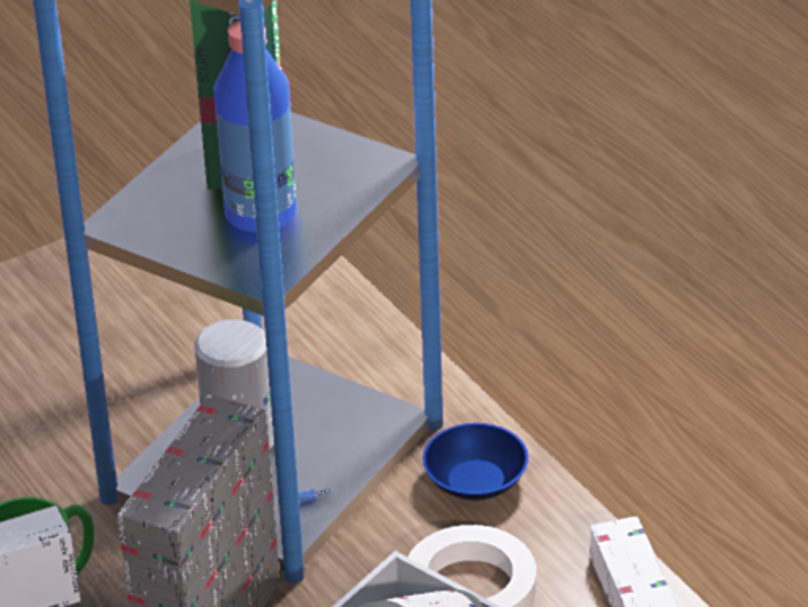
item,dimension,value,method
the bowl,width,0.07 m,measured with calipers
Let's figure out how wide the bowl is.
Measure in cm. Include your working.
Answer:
Physical span ≈ 7.0 cm, as given
No estimate is needed, so the answer is 7.0 cm.
